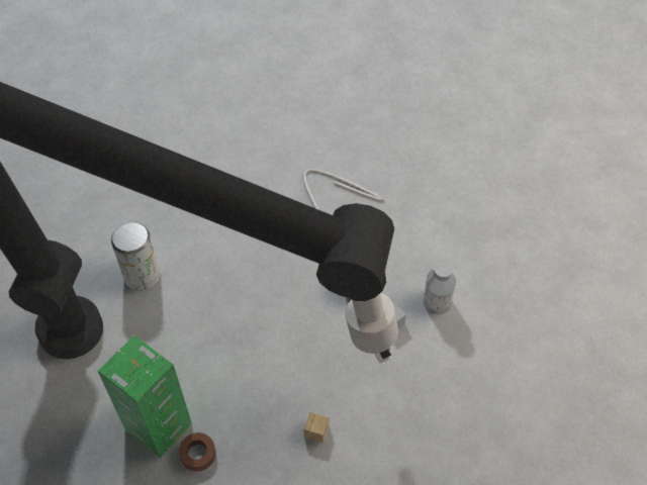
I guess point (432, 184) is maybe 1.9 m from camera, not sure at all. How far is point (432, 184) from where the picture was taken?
around 1.75 m
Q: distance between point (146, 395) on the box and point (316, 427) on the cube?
around 0.29 m
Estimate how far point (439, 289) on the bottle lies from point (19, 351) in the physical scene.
around 0.72 m
